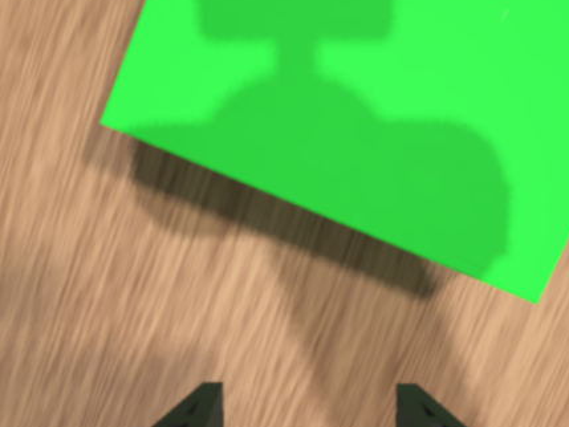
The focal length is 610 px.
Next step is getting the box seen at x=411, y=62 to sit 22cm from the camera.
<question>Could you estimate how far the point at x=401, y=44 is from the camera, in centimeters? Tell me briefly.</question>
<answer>The camera sees the point at x=401, y=44 at a depth of 20.1cm.</answer>
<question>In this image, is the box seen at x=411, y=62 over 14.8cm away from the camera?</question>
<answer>yep</answer>
